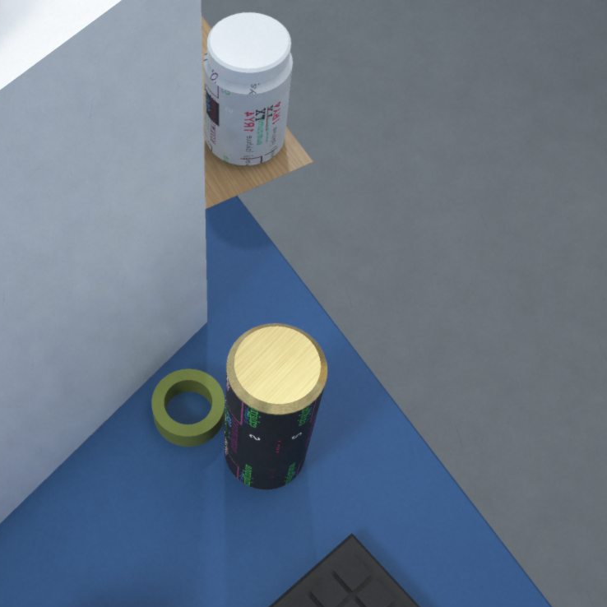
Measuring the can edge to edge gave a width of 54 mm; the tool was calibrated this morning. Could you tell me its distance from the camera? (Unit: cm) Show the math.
Actual size = 5.4 cm, as given
Edges: (225, 405), (318, 408)
Size in the image = √((318 − 225)² + (408 − 405)²) = 93 px
Focal length ≈ 840 px
Distance from the camera = focal length × actual size ÷ size in the image = 840 × 5.4 ÷ 93 = 48.8 cm
